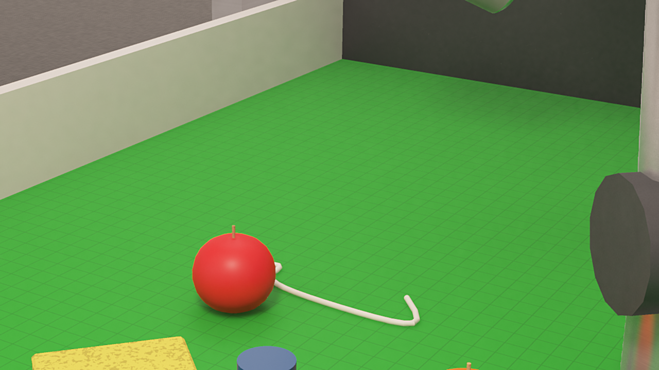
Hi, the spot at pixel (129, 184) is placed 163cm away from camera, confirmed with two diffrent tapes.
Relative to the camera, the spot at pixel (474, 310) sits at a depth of 129cm.
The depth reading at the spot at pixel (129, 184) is 163cm.
